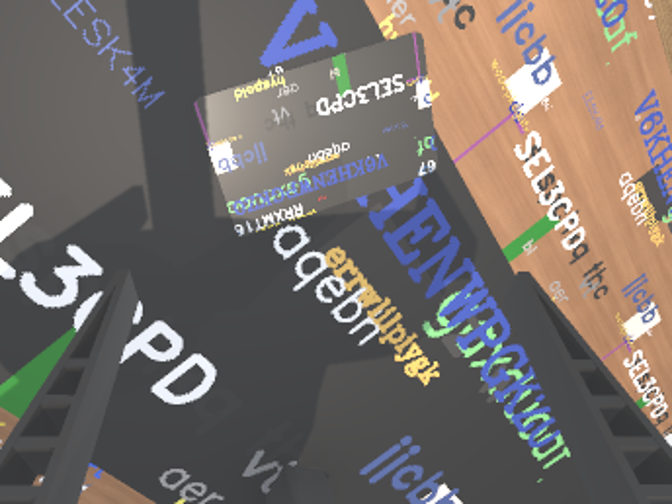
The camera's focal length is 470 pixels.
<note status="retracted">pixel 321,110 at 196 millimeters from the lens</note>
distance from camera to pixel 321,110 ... 172 millimeters
